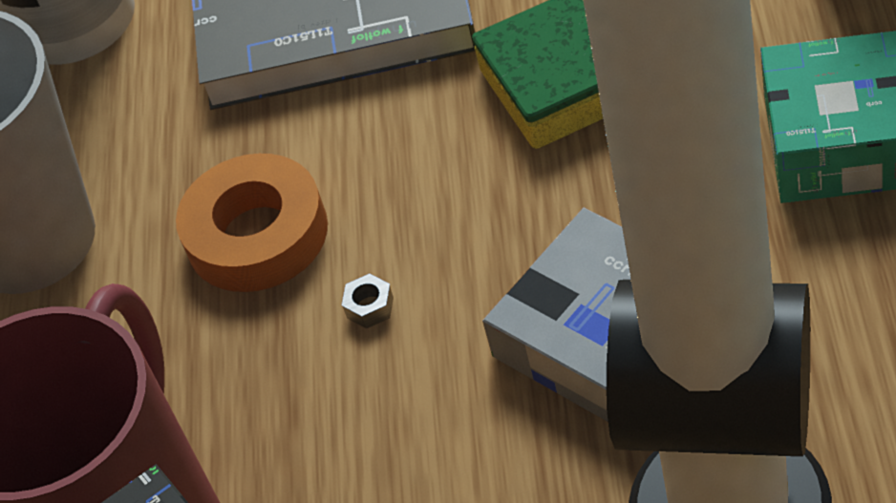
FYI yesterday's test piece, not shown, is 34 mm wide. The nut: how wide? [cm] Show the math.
Distance from the camera ≈ 84.1 cm
Opposite edges: (345, 311), (391, 291)
Span in pixels = sqrt((391 - 345)^2 + (311 - 291)^2) = 50 px
Focal length ≈ 1950 px
Actual span = distance from the camera * span in pixels / focal length = 84.1 * 50 / 1950 = 2.2 cm
